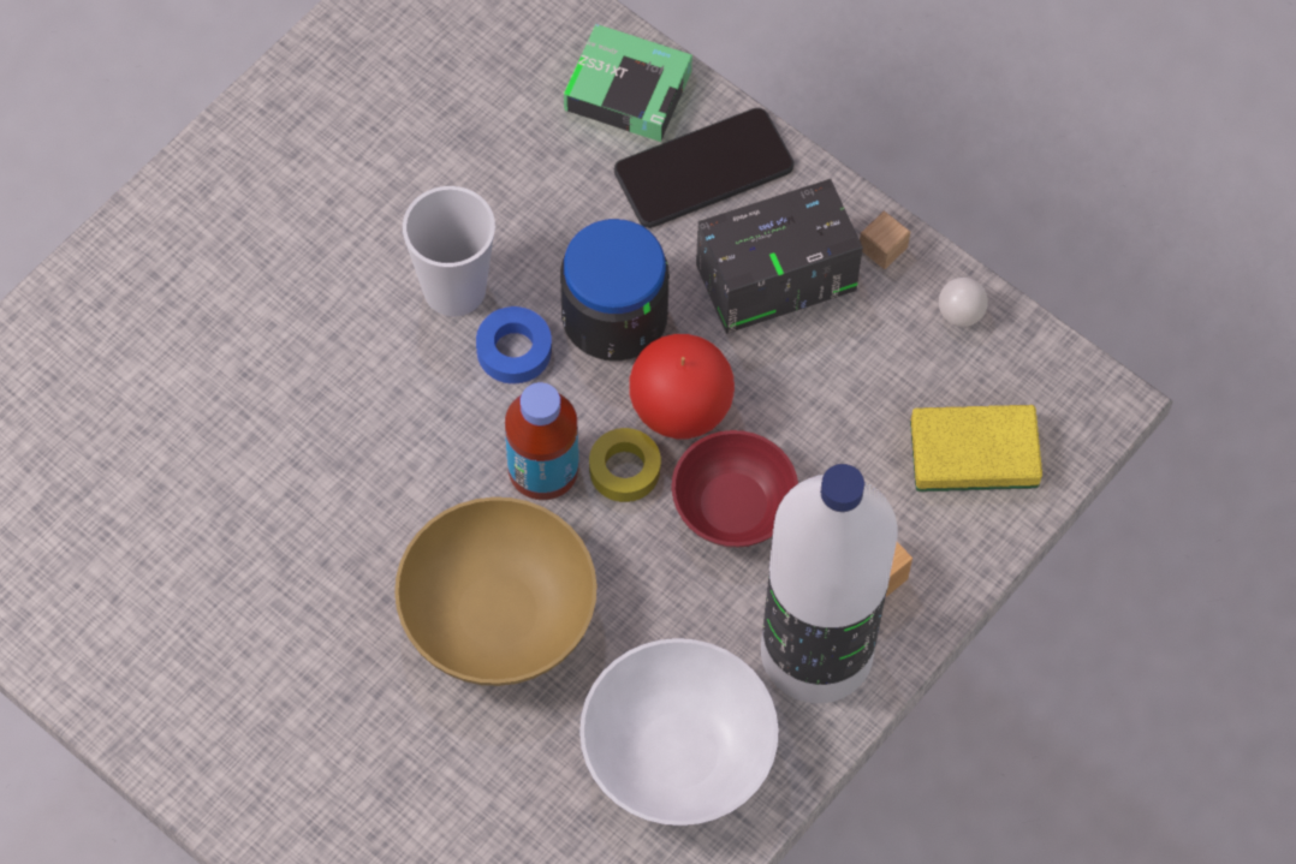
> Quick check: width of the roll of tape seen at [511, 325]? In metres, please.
approximately 0.06m
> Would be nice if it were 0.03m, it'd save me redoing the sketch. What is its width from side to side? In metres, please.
approximately 0.06m
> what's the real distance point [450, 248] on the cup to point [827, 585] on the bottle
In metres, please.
approximately 0.52m
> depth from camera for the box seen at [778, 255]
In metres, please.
approximately 2.54m
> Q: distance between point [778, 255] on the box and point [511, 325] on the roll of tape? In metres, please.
approximately 0.23m
